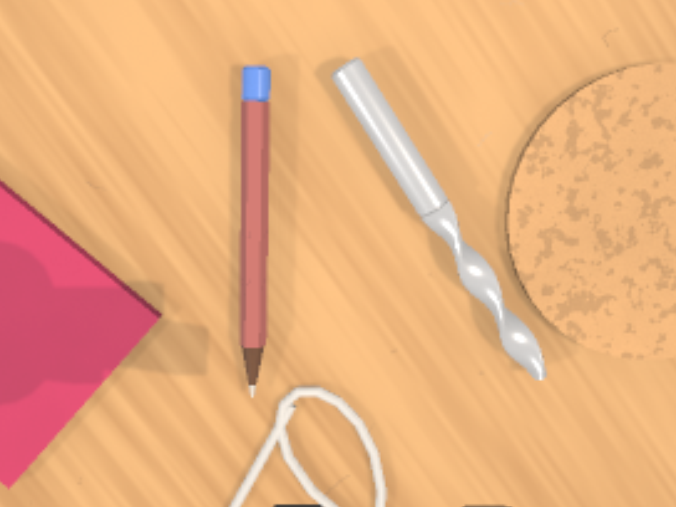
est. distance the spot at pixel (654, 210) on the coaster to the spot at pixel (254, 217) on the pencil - 12.2 cm.
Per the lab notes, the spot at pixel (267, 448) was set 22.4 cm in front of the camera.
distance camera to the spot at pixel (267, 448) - 22.4 cm.
